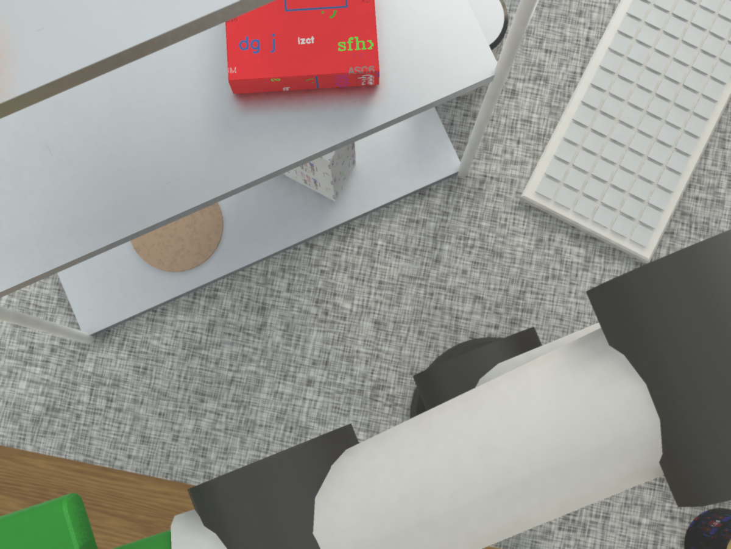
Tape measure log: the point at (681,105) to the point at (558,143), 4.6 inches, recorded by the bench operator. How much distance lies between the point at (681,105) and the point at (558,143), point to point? 4.6 inches
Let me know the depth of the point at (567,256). 39.9 inches
